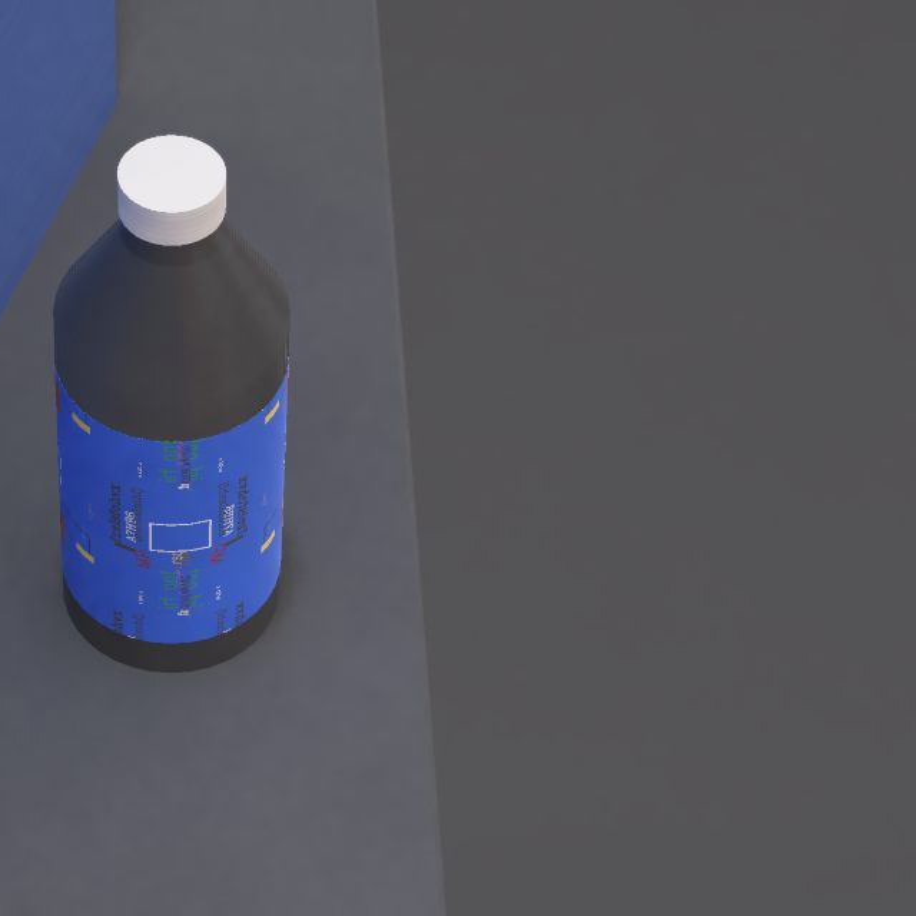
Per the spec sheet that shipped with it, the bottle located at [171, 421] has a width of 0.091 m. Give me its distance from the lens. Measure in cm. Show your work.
Physical span = 9.1 cm (your figure)
Edge pixels: (56, 404), (286, 404)
Span in pixels = 286 - 56 = 230 px
Focal length ≈ 3550 px
Distance from the camera = focal length · physical span / span in pixels = 3550 · 9.1 / 230 = 140.5 cm
